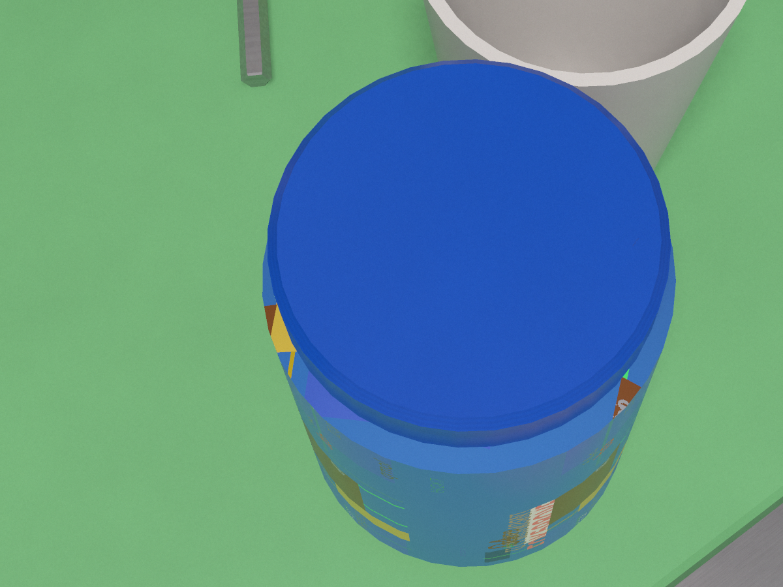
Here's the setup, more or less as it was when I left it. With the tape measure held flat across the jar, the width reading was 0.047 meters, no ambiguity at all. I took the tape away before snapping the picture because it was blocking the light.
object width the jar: 0.047 meters.
